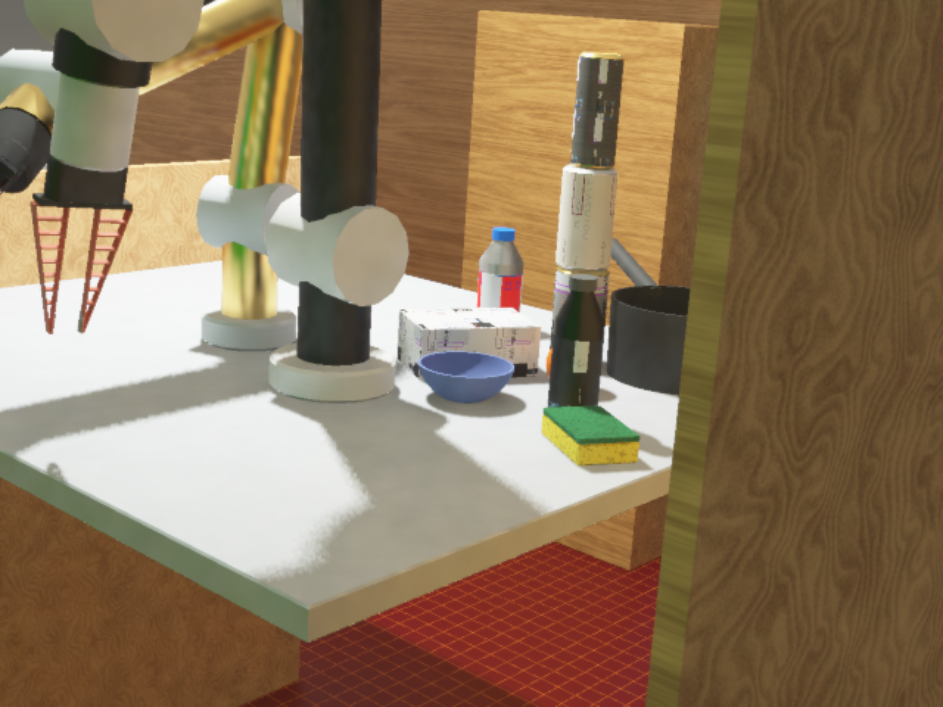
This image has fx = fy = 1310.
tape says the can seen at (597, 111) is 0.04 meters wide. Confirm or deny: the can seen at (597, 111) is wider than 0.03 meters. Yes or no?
yes

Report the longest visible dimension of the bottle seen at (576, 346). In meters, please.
0.11 meters

